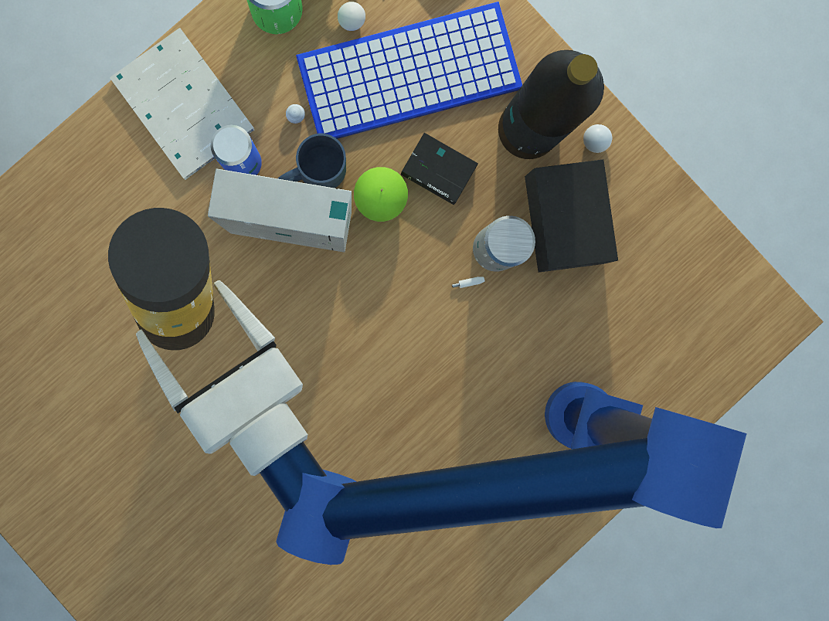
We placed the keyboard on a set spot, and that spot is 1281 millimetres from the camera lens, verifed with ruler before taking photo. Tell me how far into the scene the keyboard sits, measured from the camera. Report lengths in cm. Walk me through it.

Distance ≈ 128.1 cm (given)
So the depth is 128.1 cm.
